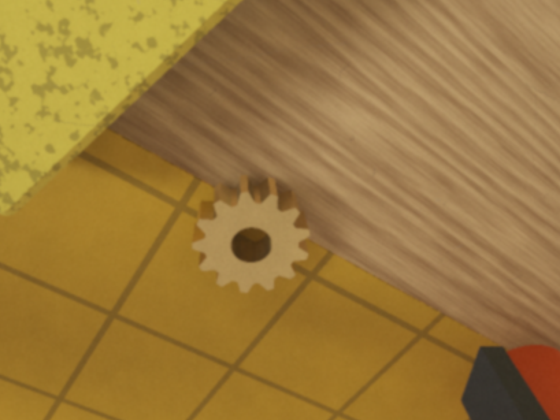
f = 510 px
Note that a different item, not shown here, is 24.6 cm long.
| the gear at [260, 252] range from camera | 15.6 cm |
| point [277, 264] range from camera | 15.4 cm |
